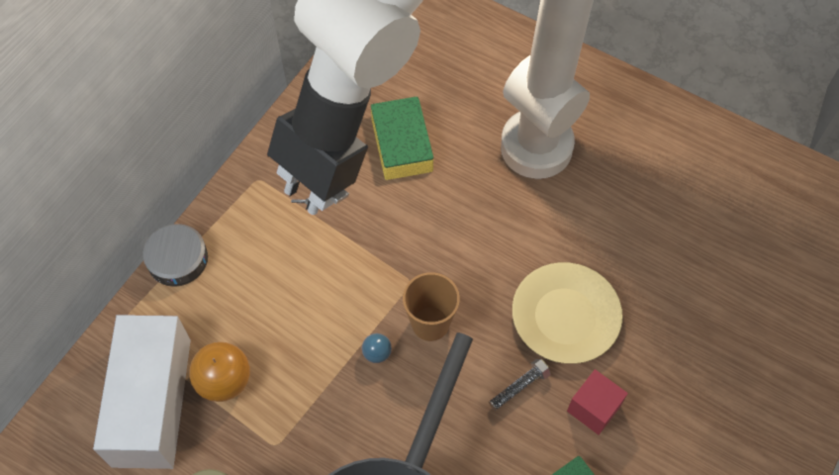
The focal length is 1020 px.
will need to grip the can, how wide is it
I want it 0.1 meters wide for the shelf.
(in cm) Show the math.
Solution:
Distance from the camera ≈ 140.4 cm
Endpoints: (148, 269), (202, 241)
Span in pixels = √((202 - 148)² + (269 - 241)²) = 61 px
Real span = distance from the camera × span in pixels / focal length = 140.4 × 61 / 1020 = 8.4 cm
